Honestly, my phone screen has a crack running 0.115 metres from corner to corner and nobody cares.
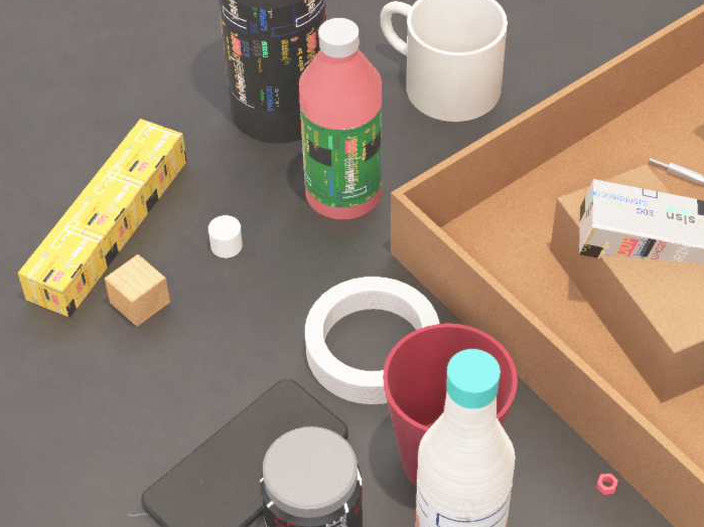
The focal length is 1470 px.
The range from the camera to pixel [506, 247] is 1.195 metres.
